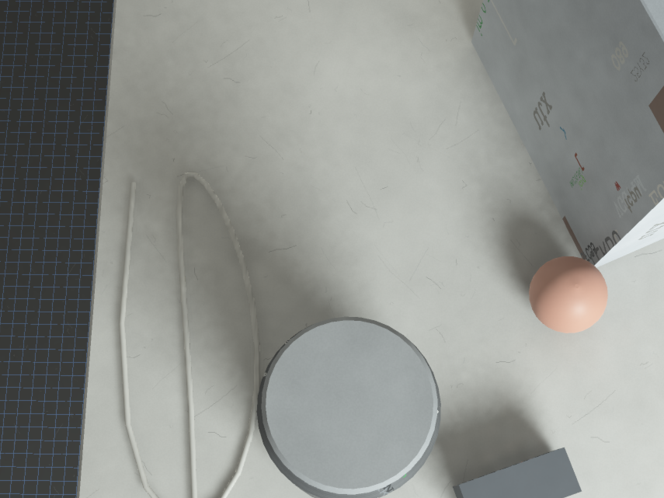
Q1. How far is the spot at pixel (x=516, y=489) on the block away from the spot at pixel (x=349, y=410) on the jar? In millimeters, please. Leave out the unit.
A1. 145

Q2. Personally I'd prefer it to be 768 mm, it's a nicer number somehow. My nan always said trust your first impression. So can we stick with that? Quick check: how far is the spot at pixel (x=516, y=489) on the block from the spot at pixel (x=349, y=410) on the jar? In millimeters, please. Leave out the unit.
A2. 145

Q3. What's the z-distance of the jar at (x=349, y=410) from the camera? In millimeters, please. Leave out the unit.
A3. 431

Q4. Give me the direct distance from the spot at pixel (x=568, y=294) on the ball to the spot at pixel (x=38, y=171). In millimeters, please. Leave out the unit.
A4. 1004

